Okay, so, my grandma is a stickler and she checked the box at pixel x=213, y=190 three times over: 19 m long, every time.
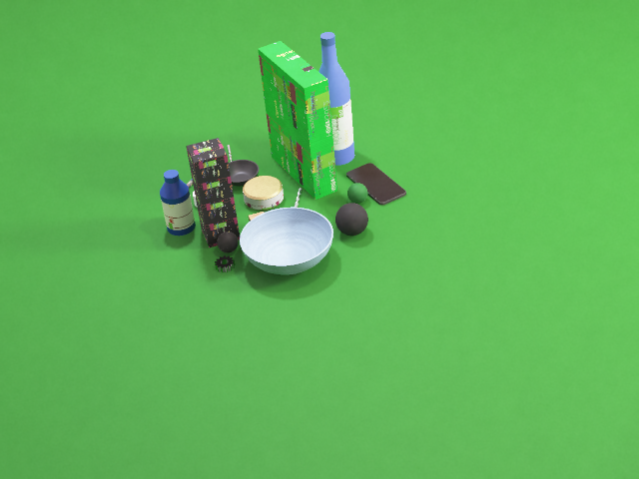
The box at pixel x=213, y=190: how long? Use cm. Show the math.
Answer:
19 m can't be right, so I'll go by the picture.
Depth ≈ 228.1 cm
Edge pixels: (204, 141), (221, 232)
Size in pixels = √((221 - 204)² + (232 - 141)²) = 93 px
Focal length ≈ 1150 px
True size = depth · size in pixels / focal length = 228.1 · 93 / 1150 = 18.4 cm
